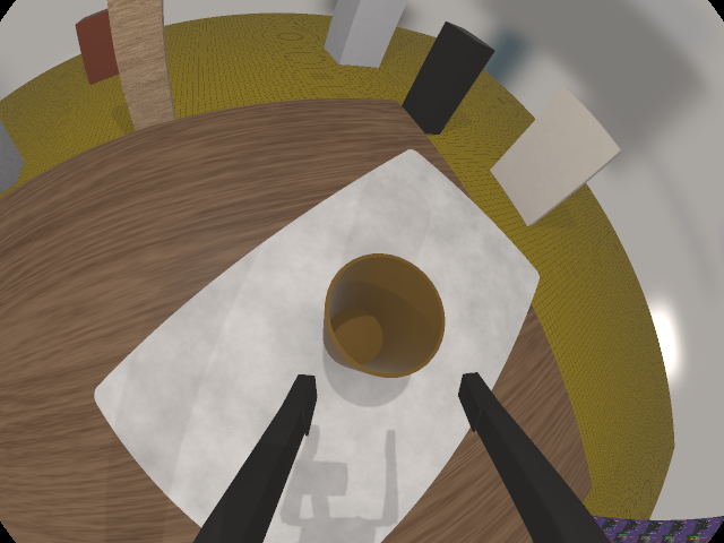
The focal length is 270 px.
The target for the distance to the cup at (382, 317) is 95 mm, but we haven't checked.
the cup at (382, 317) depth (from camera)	270 mm
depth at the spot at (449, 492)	223 mm
